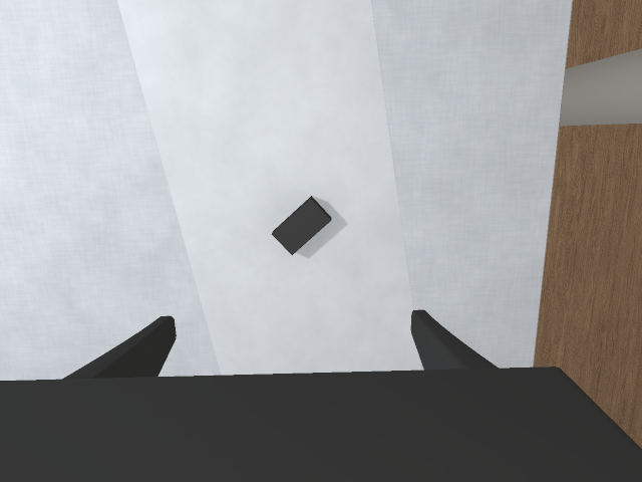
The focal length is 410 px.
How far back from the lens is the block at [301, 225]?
Somewhere near 15.1 inches.
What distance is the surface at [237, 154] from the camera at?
I'd estimate 15 inches.
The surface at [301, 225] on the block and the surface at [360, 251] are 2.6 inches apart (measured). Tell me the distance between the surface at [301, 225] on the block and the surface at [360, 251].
The answer is 2.6 inches.
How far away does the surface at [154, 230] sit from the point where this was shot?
The camera is 15.6 inches from the surface at [154, 230].
